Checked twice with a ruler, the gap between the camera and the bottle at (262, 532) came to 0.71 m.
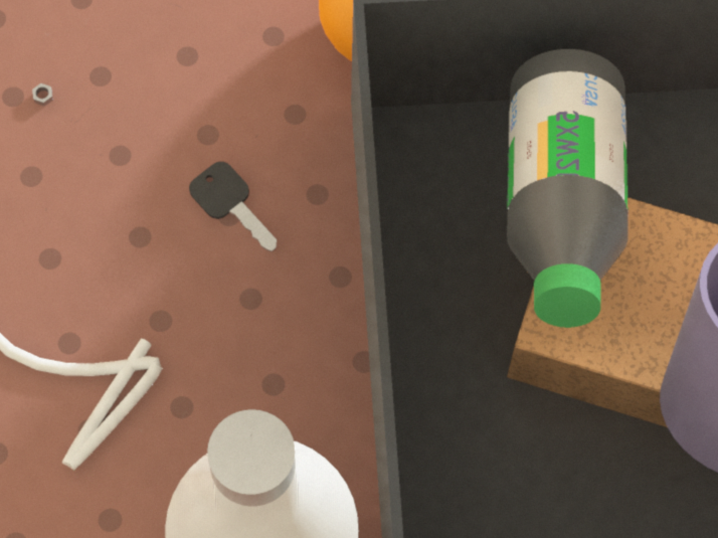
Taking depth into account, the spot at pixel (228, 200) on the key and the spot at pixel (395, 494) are 0.213 m apart.
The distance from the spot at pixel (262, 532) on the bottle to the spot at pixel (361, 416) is 0.253 m.
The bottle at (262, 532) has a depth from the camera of 0.71 m.
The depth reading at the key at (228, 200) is 0.993 m.
